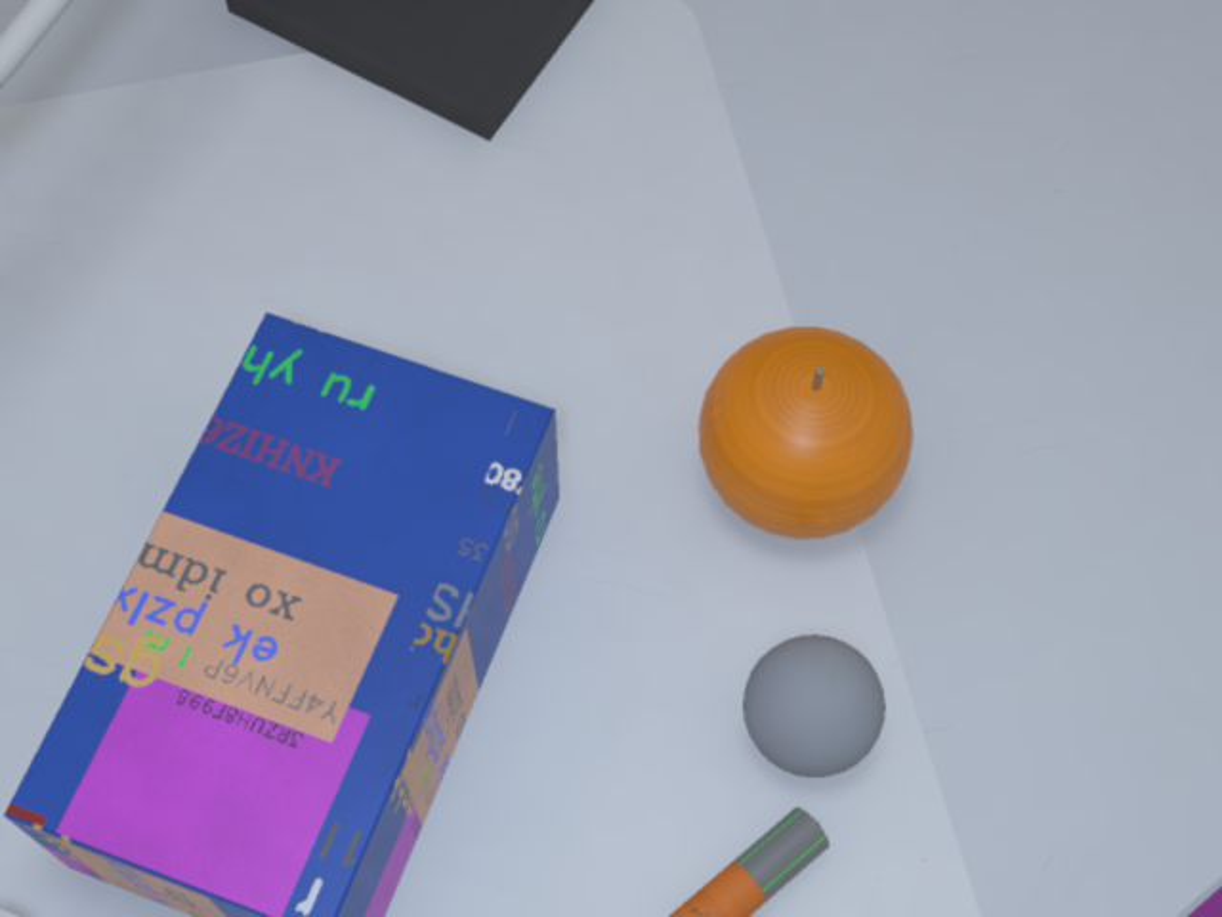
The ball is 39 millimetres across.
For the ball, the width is 39 millimetres.
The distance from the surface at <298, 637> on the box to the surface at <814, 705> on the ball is 140 millimetres.
